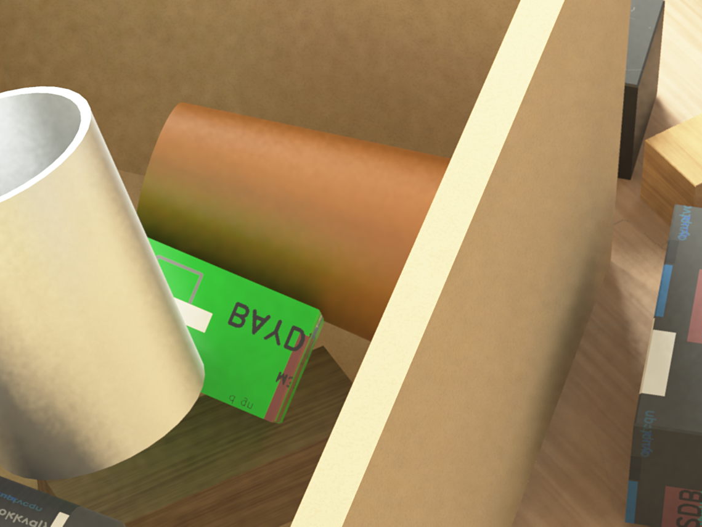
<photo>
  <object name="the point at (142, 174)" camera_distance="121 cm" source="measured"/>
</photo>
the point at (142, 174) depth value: 121 cm
